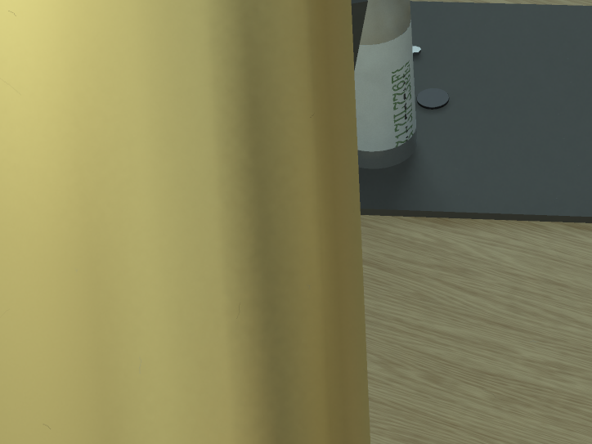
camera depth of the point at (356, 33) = 962 mm
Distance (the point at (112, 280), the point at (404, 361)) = 1620 mm
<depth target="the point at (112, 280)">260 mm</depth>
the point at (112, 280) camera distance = 260 mm
